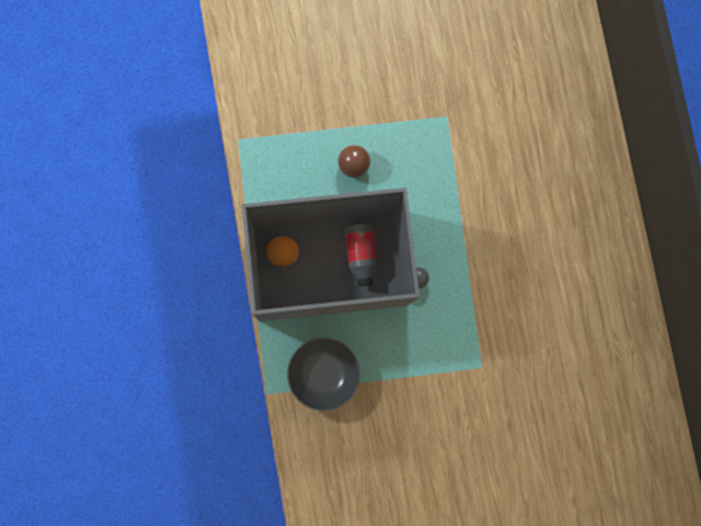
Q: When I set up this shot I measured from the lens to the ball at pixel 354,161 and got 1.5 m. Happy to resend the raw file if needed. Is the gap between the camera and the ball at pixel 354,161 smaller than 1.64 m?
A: yes
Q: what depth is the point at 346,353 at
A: 1.49 m
